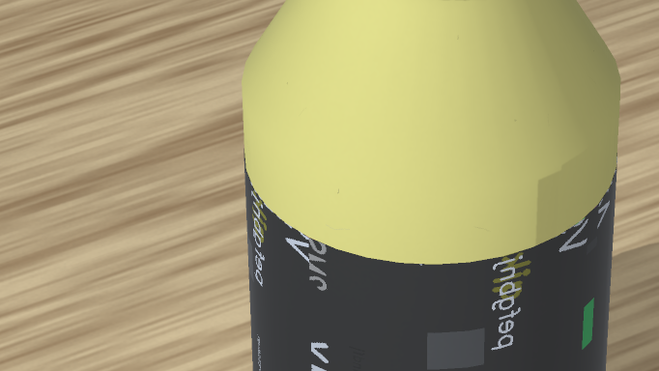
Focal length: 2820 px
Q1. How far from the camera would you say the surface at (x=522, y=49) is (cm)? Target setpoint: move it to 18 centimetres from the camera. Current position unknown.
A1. 38.3 centimetres

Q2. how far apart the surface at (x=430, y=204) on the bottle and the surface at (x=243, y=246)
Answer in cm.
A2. 13.3 centimetres

